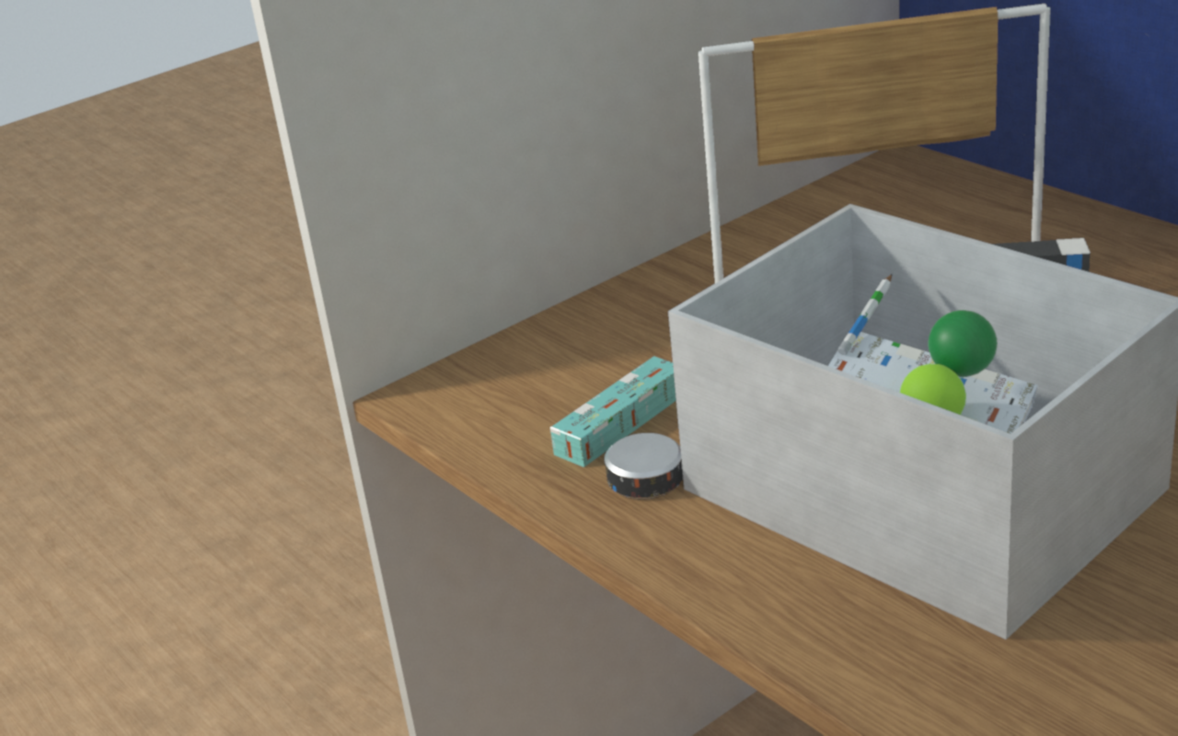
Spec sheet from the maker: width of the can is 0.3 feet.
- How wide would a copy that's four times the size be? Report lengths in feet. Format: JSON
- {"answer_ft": 1.2}
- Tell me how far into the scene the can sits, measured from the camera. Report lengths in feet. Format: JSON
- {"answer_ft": 6.3}
